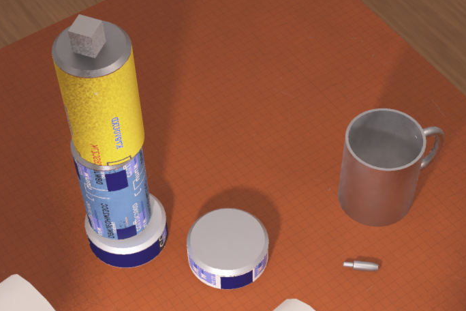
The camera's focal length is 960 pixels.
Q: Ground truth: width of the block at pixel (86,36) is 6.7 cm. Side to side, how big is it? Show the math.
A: Real size ≈ 6.7 cm (your figure)
Answer: 6.7 cm
